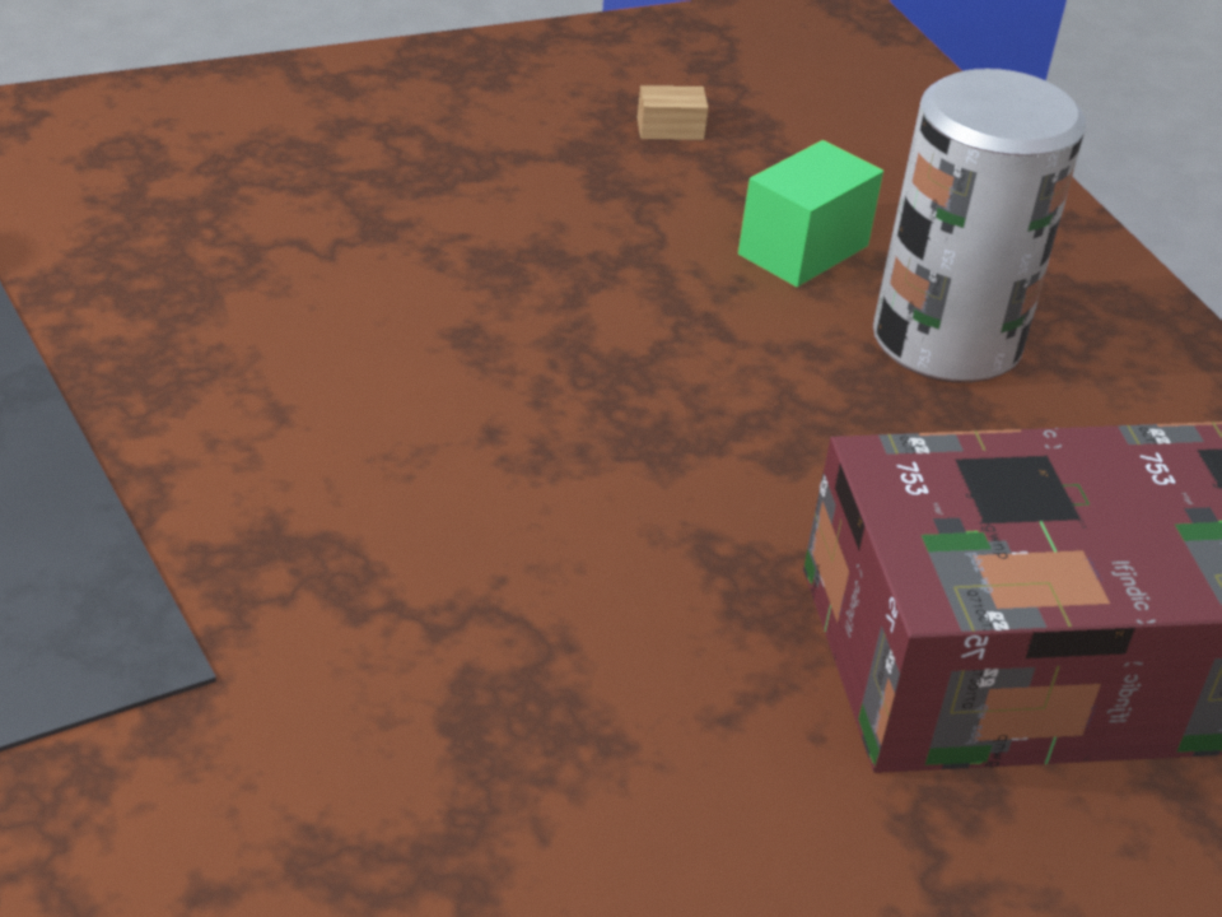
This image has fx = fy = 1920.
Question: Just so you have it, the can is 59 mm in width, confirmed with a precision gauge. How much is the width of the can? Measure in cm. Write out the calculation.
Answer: Actual span ≈ 5.9 cm (your figure)
So the width is 5.9 cm.
